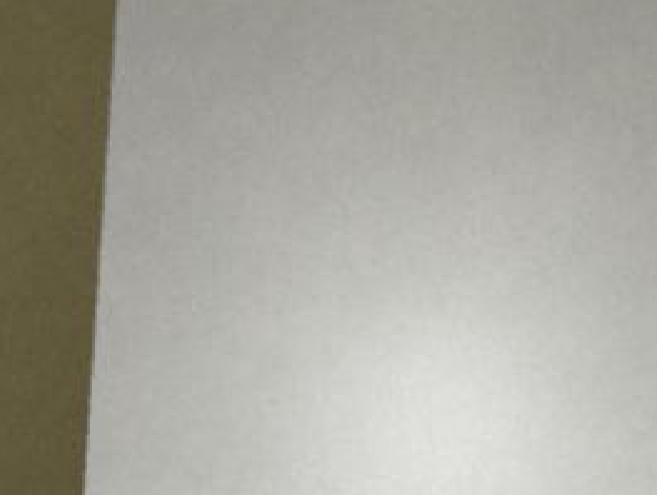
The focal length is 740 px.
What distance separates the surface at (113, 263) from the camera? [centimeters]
33.7 cm

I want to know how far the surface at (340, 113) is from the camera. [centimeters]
30.8 cm

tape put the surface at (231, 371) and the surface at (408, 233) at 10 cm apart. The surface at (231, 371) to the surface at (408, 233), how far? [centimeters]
10 cm

